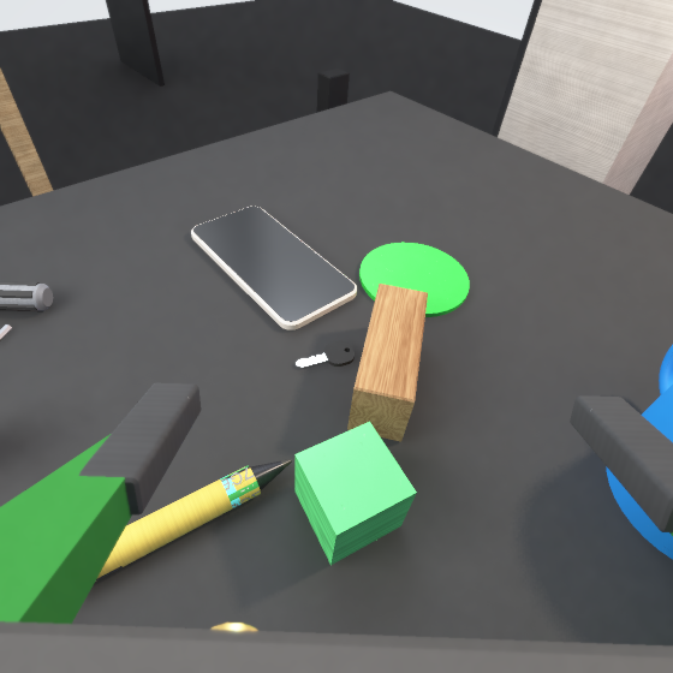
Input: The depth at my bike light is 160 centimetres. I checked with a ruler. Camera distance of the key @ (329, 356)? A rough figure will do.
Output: Approximately 31 centimetres
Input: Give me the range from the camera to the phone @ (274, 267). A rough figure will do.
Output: Approximately 37 centimetres
